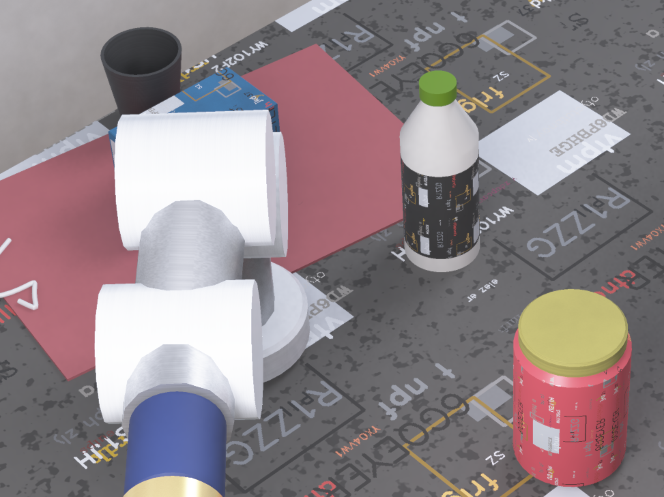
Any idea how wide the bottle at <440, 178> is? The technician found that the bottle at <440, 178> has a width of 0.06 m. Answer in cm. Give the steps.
Physical size ≈ 6.0 cm (given)
So the width is 6.0 cm.
